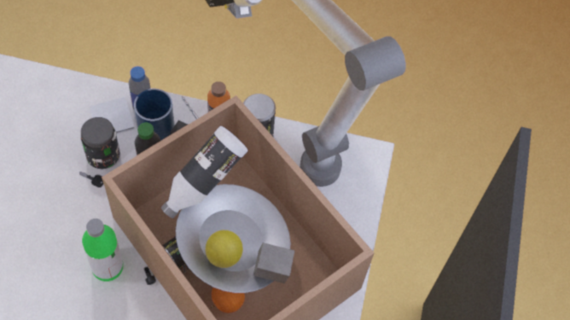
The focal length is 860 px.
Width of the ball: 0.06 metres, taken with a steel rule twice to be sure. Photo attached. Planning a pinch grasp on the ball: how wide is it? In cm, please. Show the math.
True span ≈ 6.0 cm (your figure)
So the width is 6.0 cm.
